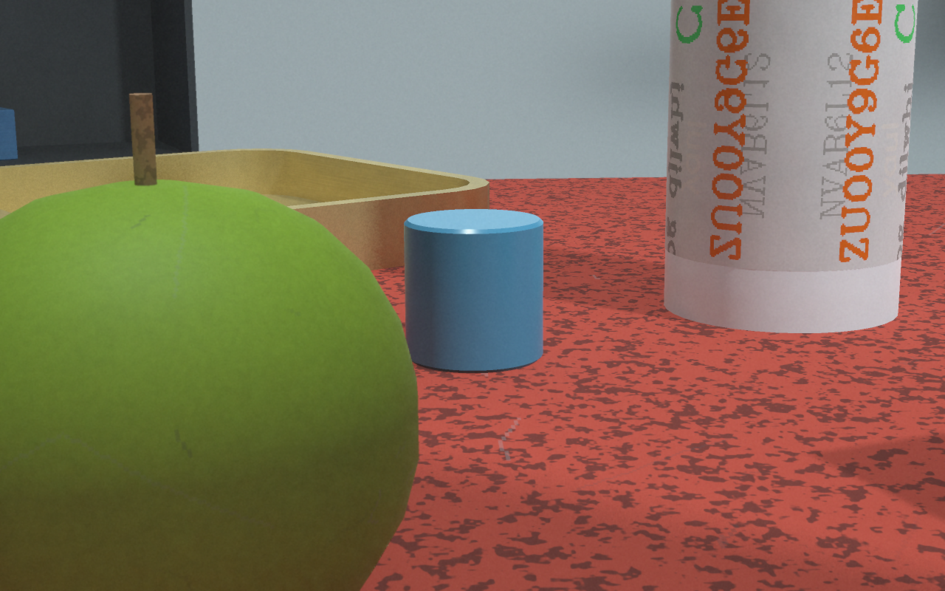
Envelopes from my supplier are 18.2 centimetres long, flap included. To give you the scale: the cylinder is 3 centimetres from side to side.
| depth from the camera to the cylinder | 28.3 centimetres |
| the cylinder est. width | 3 centimetres |
